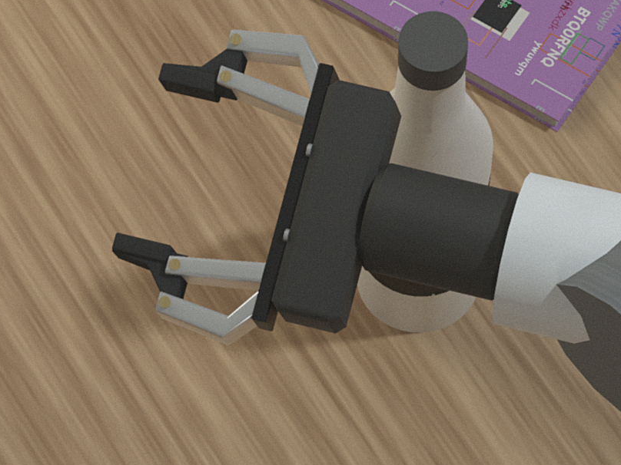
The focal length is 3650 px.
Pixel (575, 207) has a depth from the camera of 4 ft.
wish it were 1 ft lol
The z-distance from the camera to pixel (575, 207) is 4 ft.
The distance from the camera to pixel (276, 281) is 5 ft.
